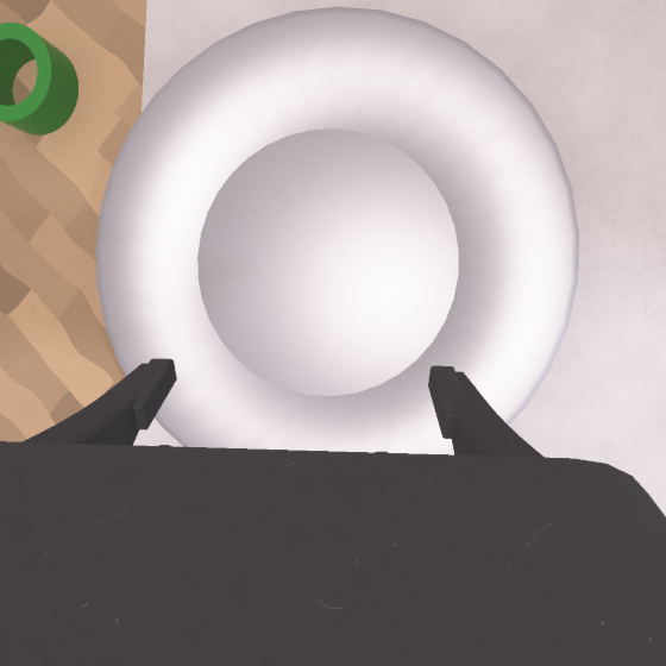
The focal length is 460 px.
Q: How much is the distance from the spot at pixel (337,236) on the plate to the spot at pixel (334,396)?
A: approx 78 millimeters
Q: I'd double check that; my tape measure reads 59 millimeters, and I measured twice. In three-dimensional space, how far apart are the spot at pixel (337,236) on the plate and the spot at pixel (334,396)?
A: You said it's 59 millimeters.
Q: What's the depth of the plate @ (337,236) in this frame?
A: That's 167 millimeters.
